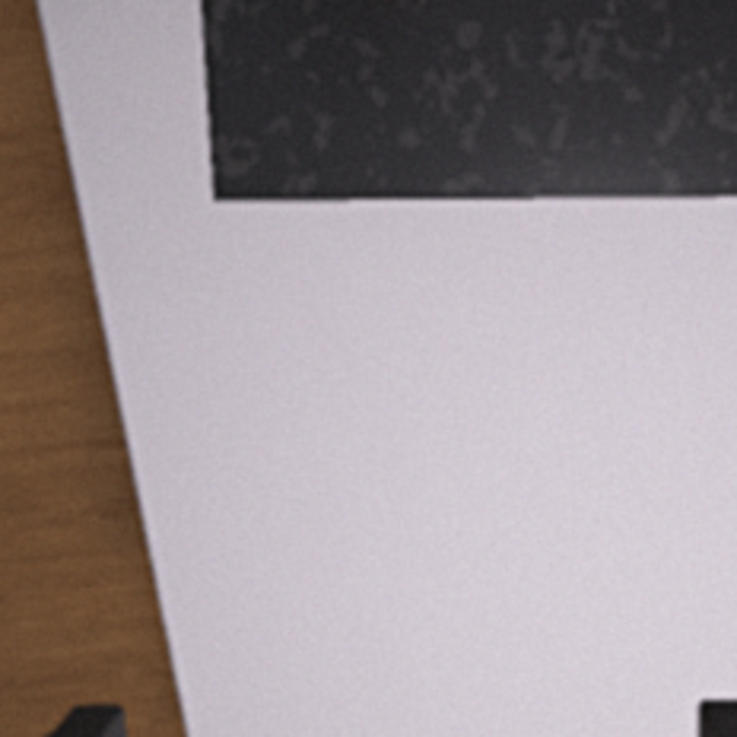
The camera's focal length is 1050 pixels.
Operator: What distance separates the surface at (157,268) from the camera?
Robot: Somewhere near 480 mm.
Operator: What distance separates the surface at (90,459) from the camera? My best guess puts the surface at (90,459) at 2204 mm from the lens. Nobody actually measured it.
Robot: Roughly 1505 mm.
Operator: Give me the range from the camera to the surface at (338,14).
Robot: It's roughly 453 mm from the lens.
